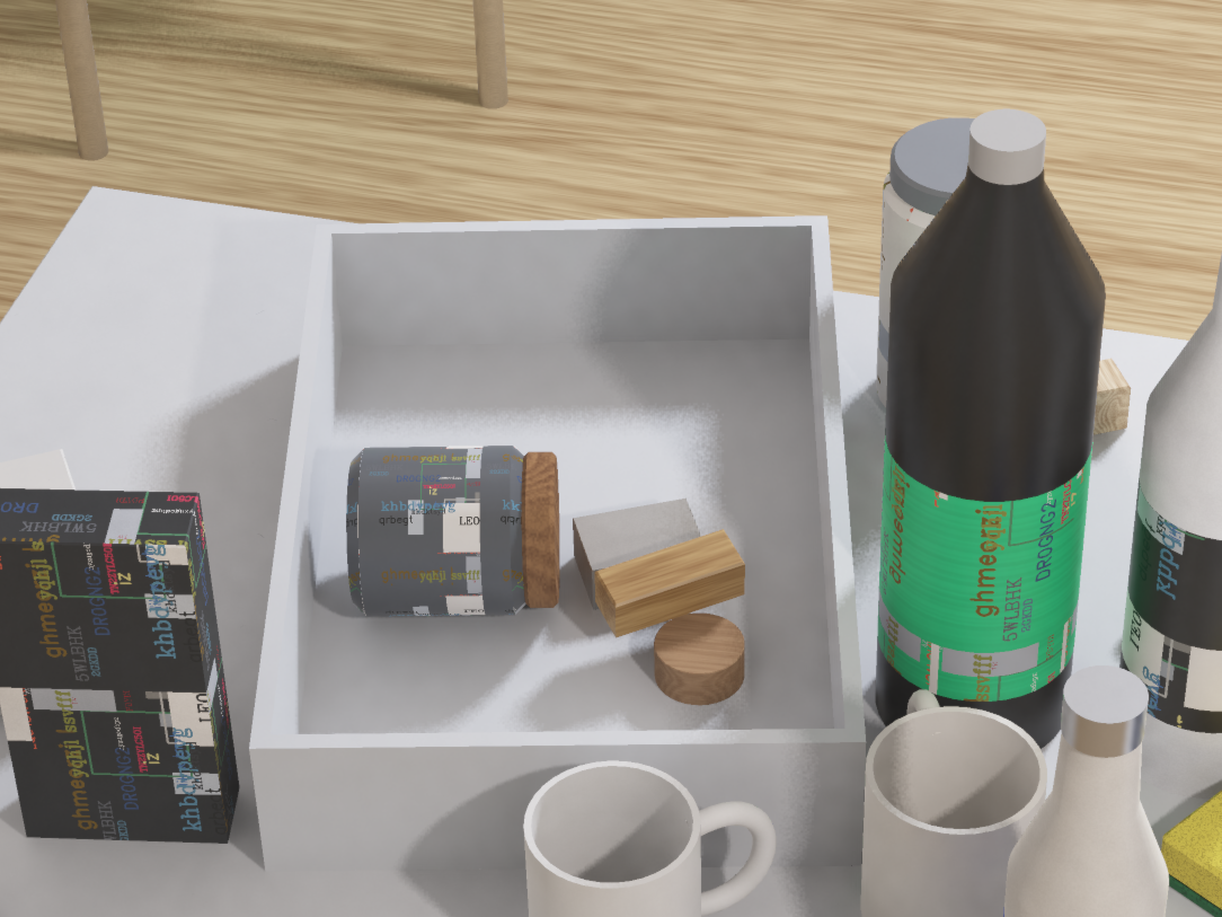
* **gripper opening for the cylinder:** 0.04 meters
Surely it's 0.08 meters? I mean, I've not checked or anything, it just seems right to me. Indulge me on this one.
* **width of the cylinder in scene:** 0.04 meters
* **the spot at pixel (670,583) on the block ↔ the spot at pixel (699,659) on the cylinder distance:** 0.04 meters
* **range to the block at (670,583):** 1.51 meters
